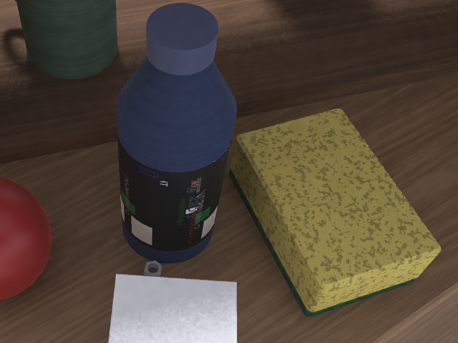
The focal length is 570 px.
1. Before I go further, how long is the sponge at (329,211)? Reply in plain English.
close to 0.119 m
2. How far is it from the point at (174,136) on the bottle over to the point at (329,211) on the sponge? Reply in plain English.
They're about 0.117 m apart.
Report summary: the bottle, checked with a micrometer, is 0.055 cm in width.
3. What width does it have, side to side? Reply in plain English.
Roughly 0.055 m. The 0.055 cm figure must have the wrong number or unit.
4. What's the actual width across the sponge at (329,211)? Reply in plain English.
Maybe 0.082 m.
